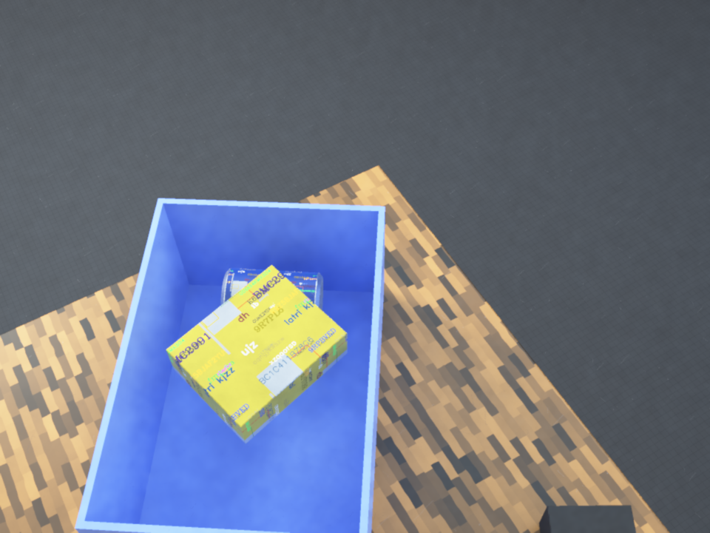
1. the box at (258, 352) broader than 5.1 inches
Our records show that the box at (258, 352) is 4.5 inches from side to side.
no
